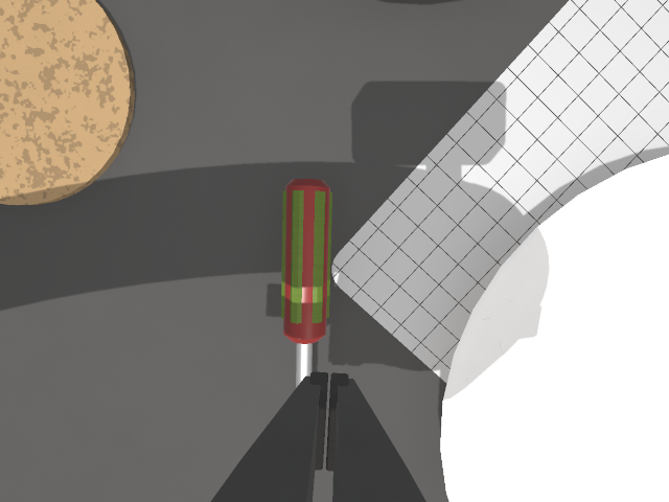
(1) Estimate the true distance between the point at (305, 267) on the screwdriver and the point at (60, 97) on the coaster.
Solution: 0.129 meters.
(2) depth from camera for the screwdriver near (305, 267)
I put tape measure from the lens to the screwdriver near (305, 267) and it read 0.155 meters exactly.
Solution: 0.155 meters.
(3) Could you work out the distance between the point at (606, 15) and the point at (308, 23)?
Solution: 0.131 meters.
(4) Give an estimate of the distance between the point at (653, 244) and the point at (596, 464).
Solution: 0.109 meters.
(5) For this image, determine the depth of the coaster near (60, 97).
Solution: 0.162 meters.
